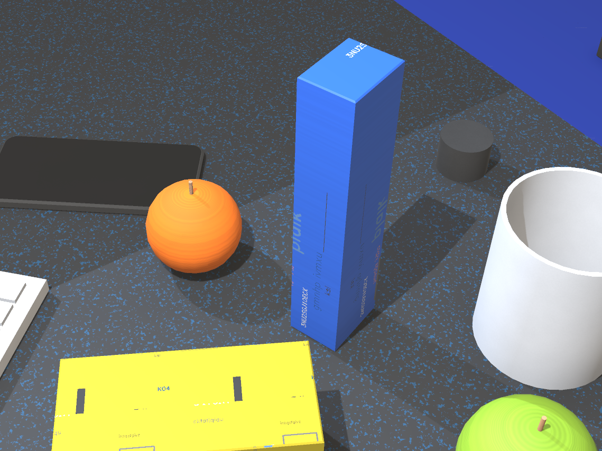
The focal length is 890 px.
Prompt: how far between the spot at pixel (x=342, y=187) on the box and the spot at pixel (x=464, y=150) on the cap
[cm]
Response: approx. 22.1 cm

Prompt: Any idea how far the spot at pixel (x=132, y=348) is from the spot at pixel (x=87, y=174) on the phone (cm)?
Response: approx. 16.5 cm

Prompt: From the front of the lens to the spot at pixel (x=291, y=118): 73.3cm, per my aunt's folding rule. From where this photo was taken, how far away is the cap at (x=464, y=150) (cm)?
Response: approx. 66.2 cm

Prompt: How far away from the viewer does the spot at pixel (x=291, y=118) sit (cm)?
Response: 73.3 cm

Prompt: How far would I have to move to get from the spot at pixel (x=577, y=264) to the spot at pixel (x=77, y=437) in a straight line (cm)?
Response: approx. 33.5 cm

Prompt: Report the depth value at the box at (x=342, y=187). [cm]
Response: approx. 46.8 cm

